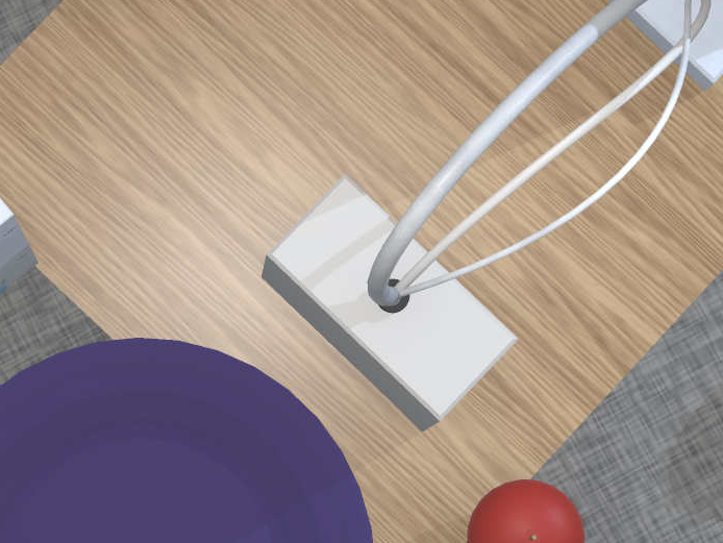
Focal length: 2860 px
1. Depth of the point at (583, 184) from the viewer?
Looks like 1.62 meters.
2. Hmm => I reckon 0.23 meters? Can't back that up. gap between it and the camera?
1.62 meters from the camera.
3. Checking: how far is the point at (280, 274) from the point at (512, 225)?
It comes to 0.17 meters.
